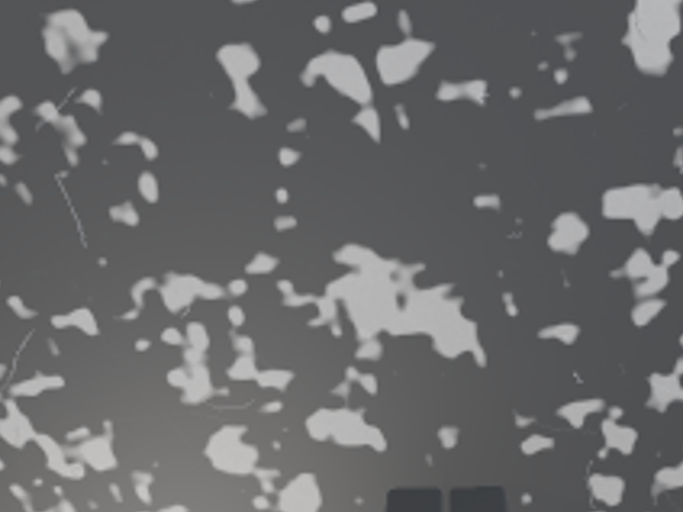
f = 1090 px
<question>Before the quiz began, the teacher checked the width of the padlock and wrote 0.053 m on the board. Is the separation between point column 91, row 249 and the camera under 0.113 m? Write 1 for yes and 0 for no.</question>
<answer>0</answer>
